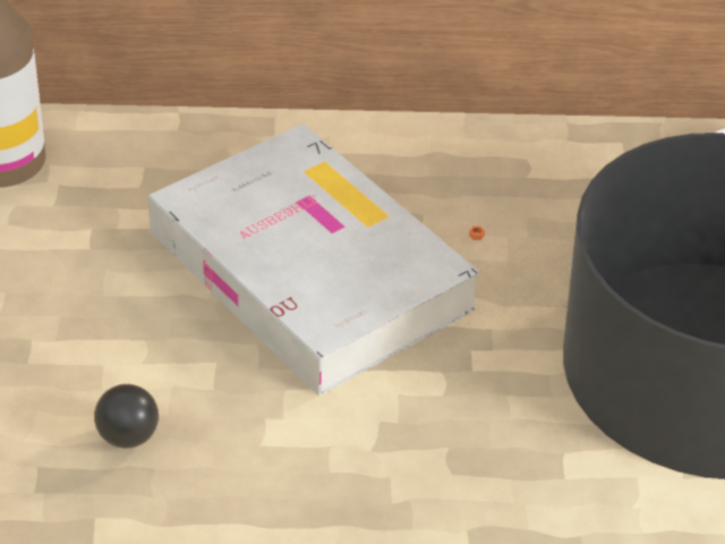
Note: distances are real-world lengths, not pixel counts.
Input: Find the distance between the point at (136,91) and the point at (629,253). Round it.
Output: The distance is about 66 centimeters.
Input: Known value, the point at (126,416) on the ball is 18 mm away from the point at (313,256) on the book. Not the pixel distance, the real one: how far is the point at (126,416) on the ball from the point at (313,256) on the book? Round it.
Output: I think there's been a mix-up: it looks like 18 centimeters, not 18 mm.
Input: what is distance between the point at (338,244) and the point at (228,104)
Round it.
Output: Looks like 56 centimeters.
